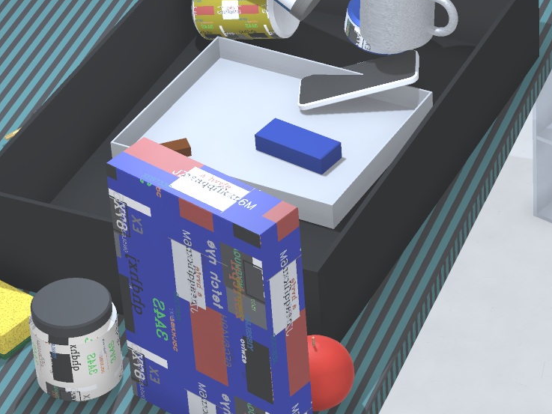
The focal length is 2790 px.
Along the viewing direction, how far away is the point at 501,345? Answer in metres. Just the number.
4.11
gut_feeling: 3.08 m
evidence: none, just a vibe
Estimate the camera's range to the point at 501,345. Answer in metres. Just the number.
4.11
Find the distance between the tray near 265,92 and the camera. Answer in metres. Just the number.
3.2
